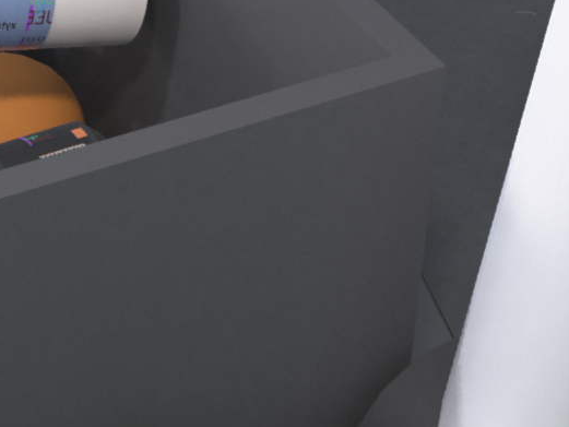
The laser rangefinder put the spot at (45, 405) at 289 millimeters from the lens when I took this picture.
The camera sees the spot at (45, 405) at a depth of 289 millimeters.
